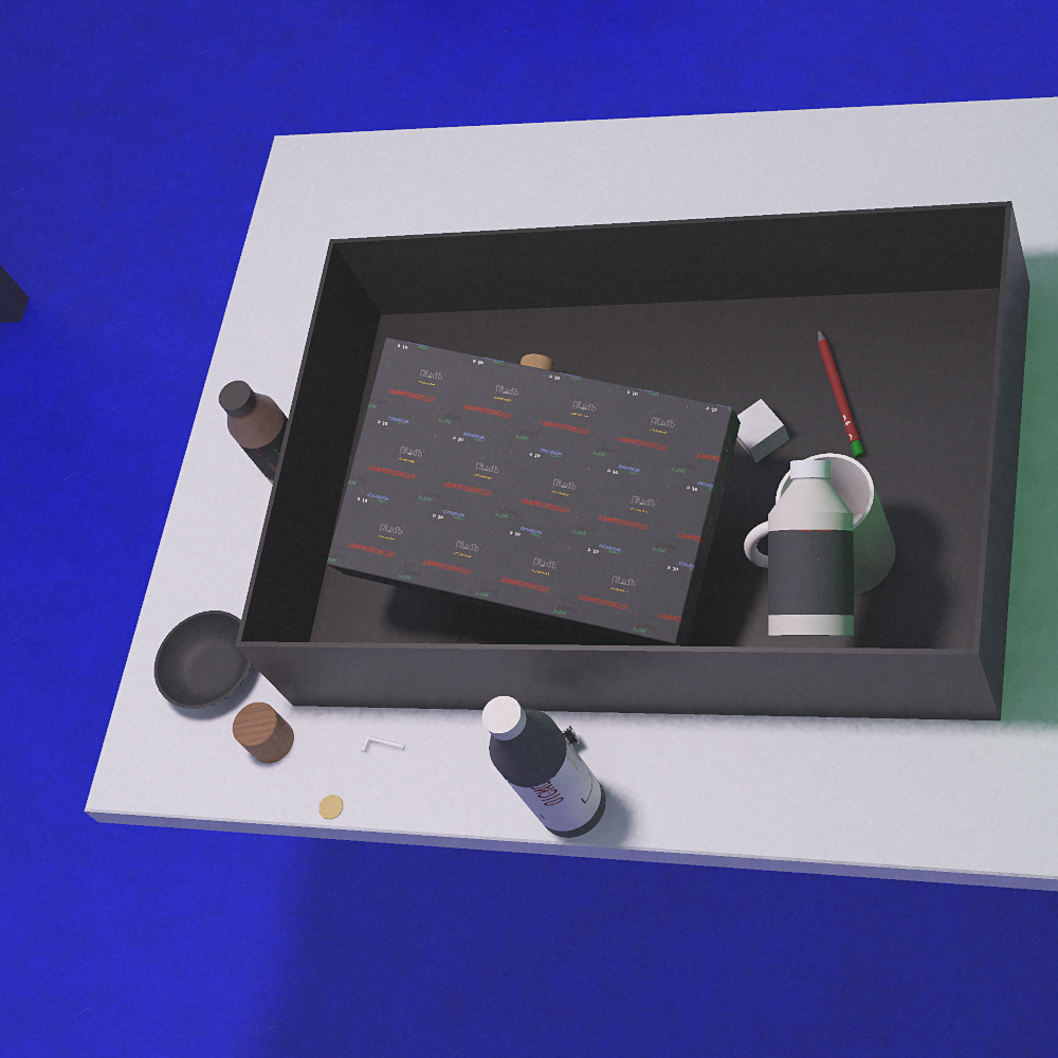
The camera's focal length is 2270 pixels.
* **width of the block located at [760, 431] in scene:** 0.04 meters
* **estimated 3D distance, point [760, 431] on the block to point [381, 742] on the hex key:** 0.41 meters
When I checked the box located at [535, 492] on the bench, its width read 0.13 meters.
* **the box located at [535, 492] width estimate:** 0.13 meters
